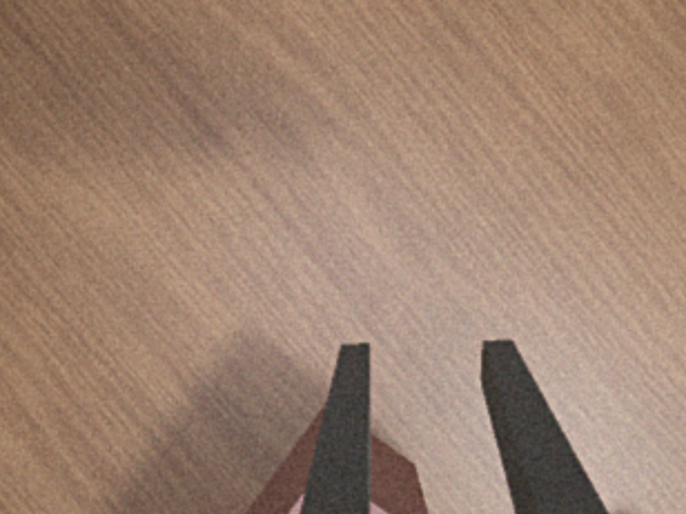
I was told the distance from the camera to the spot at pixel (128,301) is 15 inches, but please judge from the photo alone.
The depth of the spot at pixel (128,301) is 8.8 inches.
